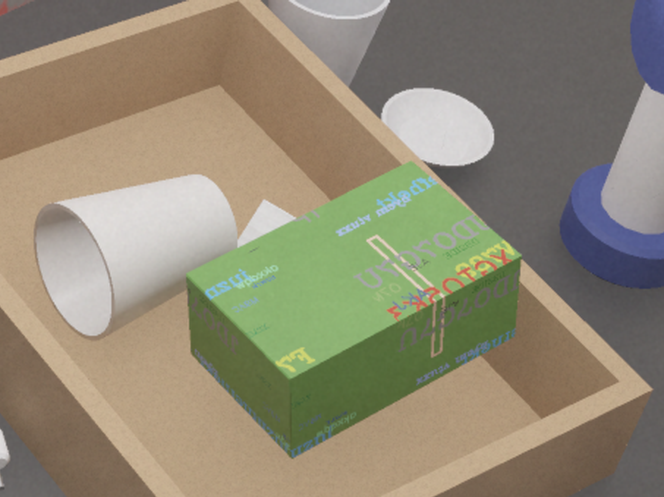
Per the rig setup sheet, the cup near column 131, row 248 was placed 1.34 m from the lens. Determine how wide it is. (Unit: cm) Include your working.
Depth ~ 134.0 cm (your figure)
Edges: (124, 188), (149, 310)
Apparent size = sqrt((149 - 124)**2 + (310 - 188)**2) = 125 px
Focal length ~ 2250 px
Real size = depth * apparent size / focal length = 134.0 * 125 / 2250 = 7.4 cm
